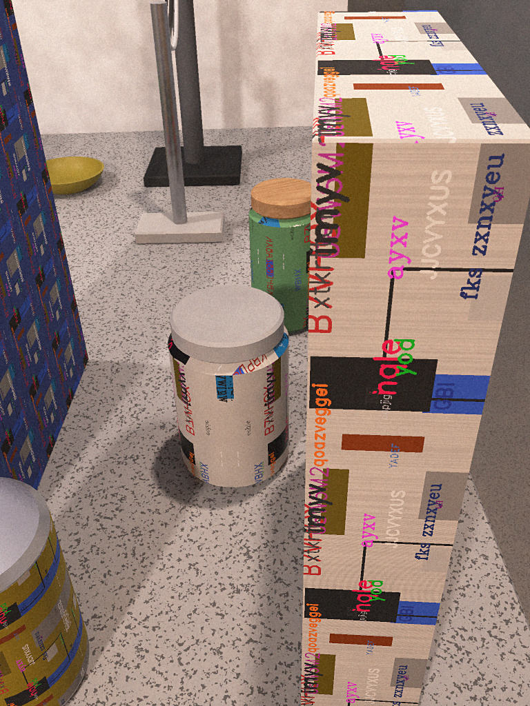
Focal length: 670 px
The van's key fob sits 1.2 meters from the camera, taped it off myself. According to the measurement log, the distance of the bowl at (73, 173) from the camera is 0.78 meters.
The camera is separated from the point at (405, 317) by 0.162 meters.
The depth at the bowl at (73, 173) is 0.78 meters.
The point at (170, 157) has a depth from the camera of 0.608 meters.
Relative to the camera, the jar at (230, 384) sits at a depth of 0.336 meters.
